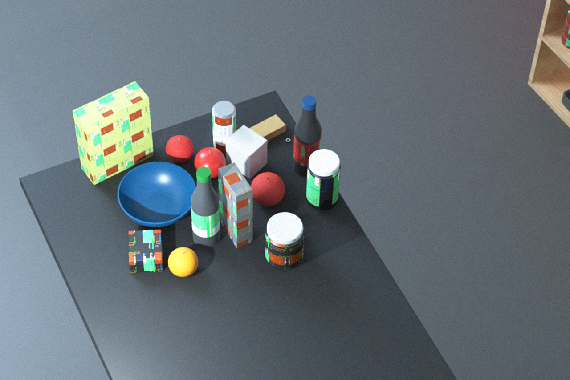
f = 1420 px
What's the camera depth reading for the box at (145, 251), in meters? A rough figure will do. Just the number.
3.1

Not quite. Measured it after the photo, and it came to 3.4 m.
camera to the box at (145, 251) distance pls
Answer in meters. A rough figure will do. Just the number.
3.4

